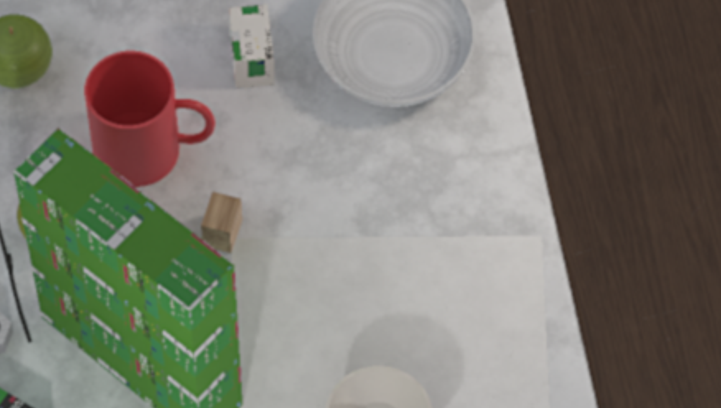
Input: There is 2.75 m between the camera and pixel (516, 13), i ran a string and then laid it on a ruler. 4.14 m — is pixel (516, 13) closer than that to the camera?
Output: yes
